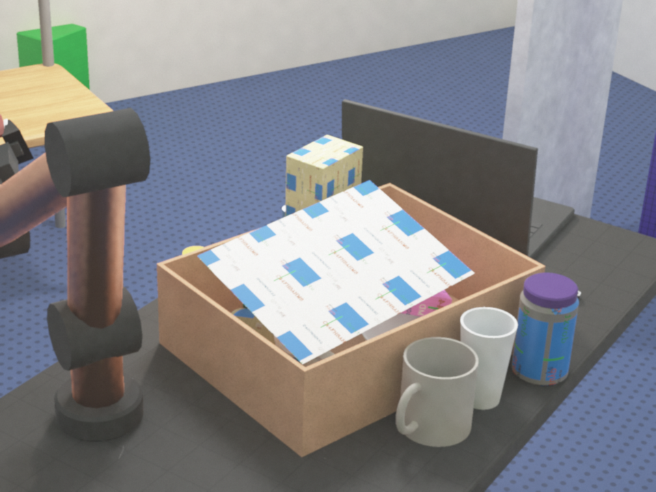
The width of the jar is 0.07 m.
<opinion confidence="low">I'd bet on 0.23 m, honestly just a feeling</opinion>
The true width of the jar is 0.07 m.
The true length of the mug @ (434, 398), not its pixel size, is 0.13 m.
